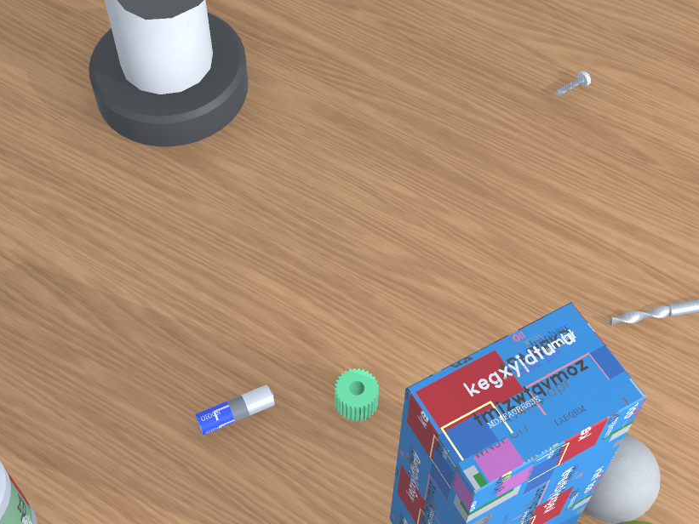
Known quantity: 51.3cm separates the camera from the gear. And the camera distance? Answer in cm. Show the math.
Depth ≈ 51.3 cm, as given
Answer: 51.3 cm
